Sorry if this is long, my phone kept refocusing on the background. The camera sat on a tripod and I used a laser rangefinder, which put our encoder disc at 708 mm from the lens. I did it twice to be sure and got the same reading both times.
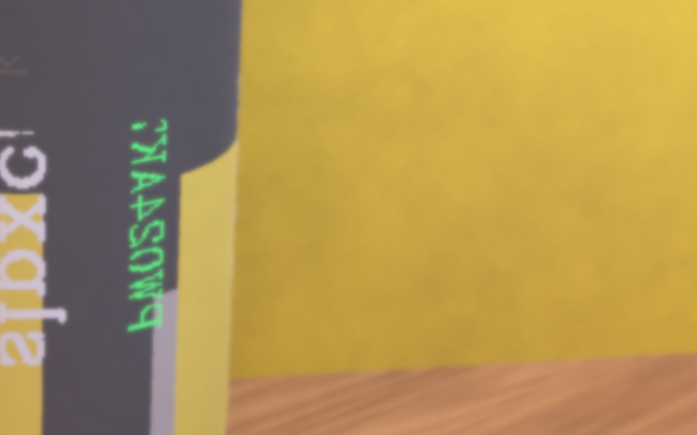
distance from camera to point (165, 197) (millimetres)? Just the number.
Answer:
315
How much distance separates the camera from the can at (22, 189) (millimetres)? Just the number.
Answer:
304
